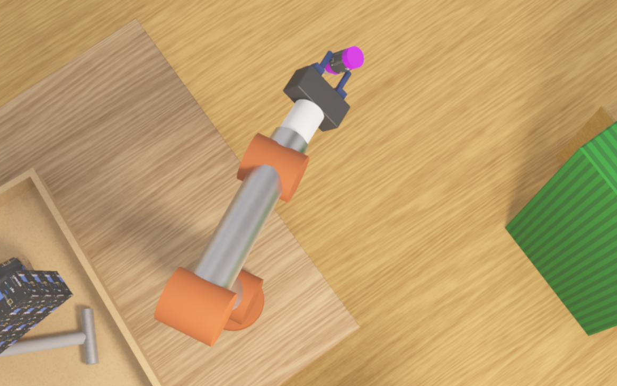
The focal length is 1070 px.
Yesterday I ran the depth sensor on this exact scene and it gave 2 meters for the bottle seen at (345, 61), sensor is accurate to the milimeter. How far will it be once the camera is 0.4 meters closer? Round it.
That would be 1.6 meters.
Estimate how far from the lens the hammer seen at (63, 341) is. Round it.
That's 2.1 meters.
